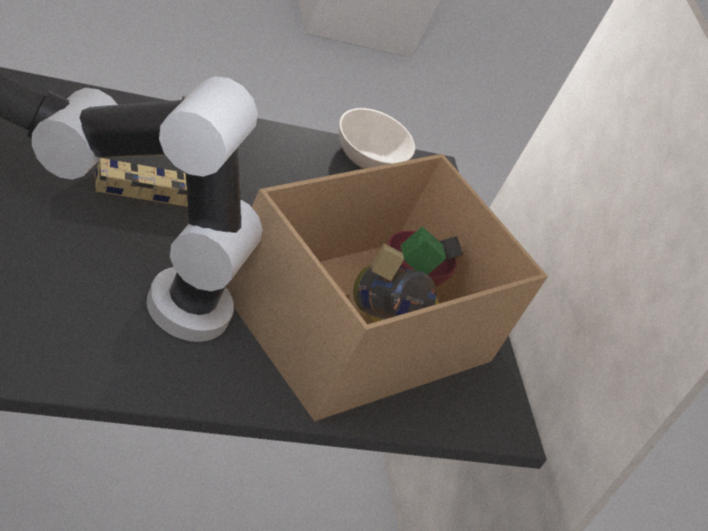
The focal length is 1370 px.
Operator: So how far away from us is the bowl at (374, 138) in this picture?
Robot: 2.7 meters.
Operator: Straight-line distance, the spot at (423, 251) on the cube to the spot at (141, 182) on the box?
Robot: 0.5 meters.
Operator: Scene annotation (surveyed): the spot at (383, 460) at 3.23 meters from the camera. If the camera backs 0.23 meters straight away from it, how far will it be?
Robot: 3.46 meters.
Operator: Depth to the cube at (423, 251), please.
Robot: 2.21 meters.
